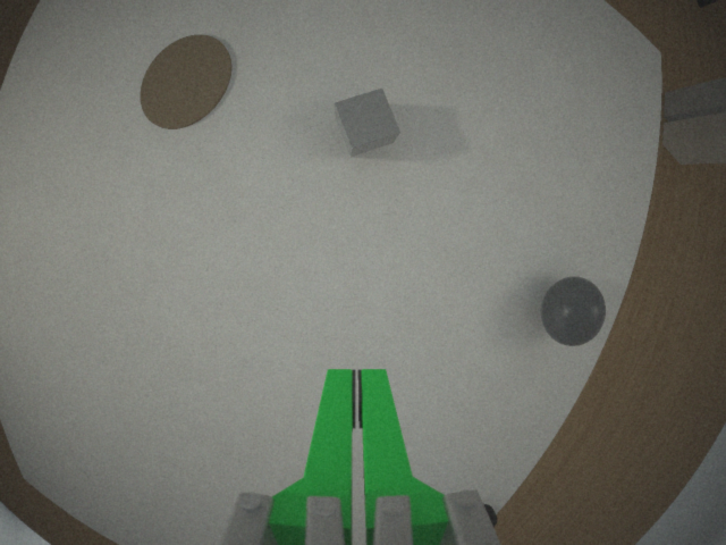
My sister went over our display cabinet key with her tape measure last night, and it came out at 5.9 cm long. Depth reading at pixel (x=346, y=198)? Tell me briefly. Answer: The camera sees pixel (x=346, y=198) at a depth of 25.8 cm.
